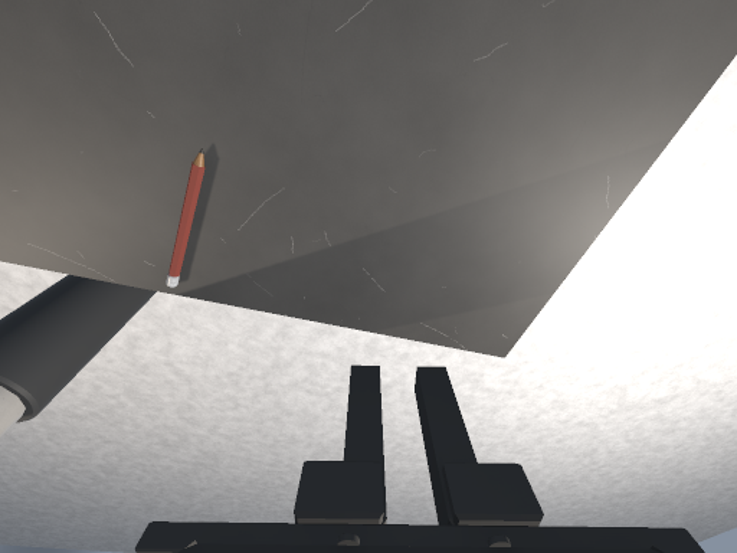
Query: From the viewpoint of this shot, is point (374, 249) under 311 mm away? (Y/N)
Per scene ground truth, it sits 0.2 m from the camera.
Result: Y
